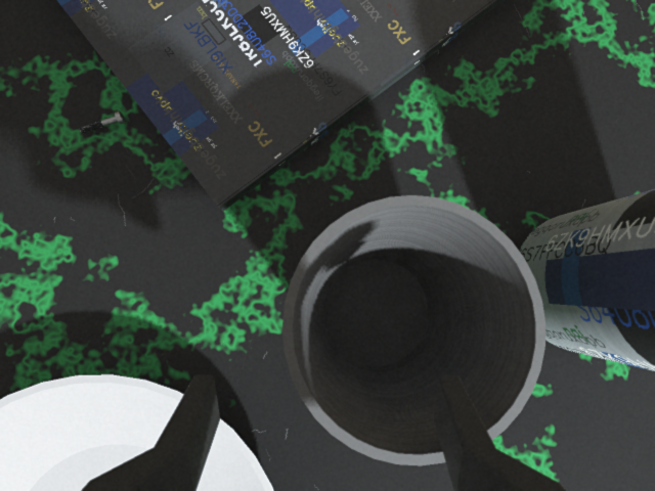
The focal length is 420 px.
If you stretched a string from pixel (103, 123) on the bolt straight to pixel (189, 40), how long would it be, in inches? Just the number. 2.2
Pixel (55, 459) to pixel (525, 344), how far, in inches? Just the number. 7.7
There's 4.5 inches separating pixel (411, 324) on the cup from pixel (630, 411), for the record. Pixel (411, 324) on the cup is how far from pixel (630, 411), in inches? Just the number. 4.5
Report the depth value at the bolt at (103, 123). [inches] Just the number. 7.7
